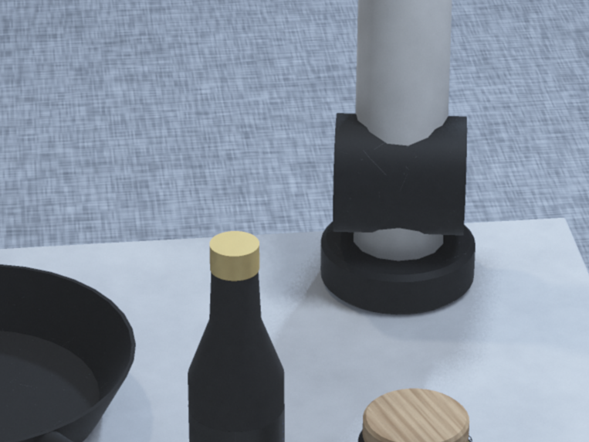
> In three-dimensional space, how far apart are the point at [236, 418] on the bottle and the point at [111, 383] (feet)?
0.8 ft
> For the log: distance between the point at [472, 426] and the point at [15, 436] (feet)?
1 ft
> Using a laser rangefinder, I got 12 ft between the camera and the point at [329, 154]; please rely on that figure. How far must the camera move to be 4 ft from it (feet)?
8 ft
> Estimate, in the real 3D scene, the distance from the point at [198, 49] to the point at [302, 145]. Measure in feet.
1.2 ft
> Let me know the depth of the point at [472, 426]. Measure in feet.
5.5 ft
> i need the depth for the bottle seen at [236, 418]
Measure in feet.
4.8 ft
